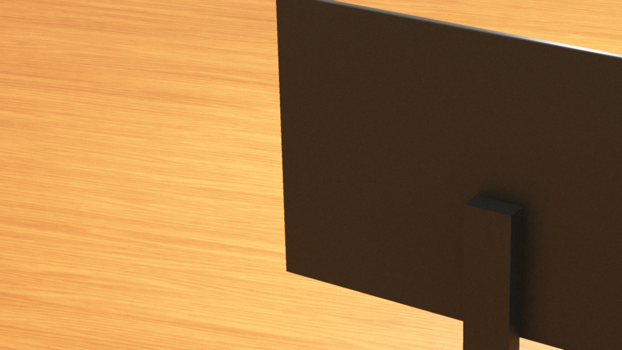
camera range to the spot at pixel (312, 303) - 7.6 feet
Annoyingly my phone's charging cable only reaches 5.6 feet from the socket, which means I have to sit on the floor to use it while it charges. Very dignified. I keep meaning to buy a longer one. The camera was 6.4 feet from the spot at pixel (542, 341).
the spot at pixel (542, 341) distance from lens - 6.4 feet
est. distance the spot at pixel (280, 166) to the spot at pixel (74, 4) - 2.7 feet
